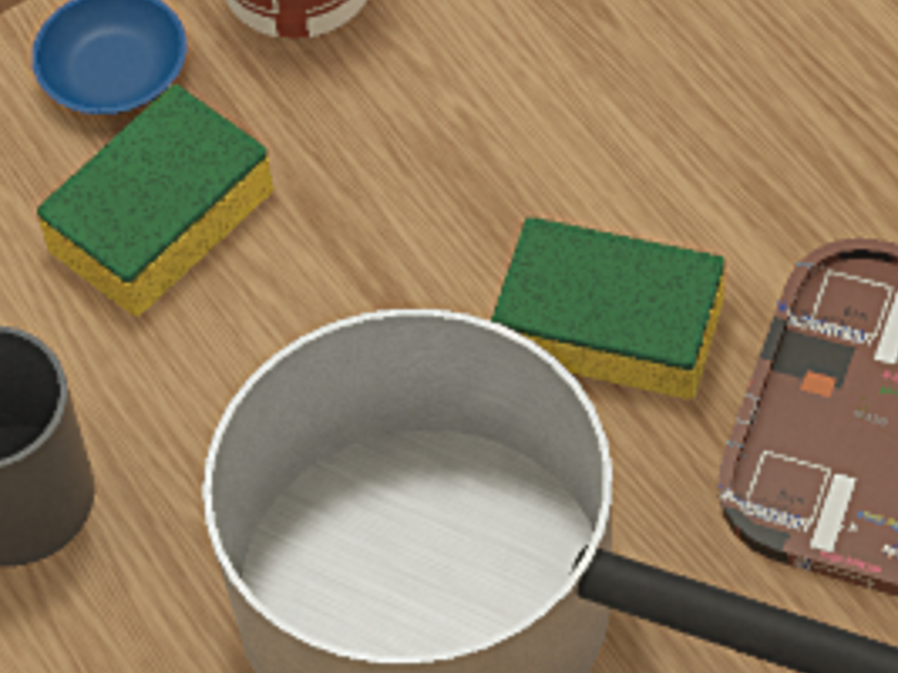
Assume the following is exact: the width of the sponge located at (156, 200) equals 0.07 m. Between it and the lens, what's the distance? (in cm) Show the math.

True span ≈ 7.0 cm (from the question)
Endpoints: (107, 146), (206, 252)
Span in the image = √((206 - 107)² + (252 - 146)²) = 145 px
Focal length ≈ 3460 px
Distance from the camera = focal length · true span / span in the image = 3460 · 7.0 / 145 = 167.0 cm
